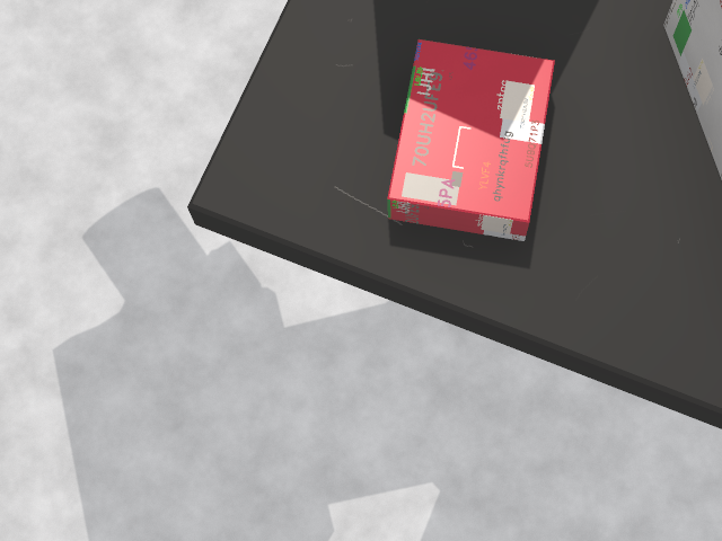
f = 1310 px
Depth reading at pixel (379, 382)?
1.539 metres

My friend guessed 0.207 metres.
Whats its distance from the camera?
1.539 metres

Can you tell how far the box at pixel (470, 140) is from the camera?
0.602 metres

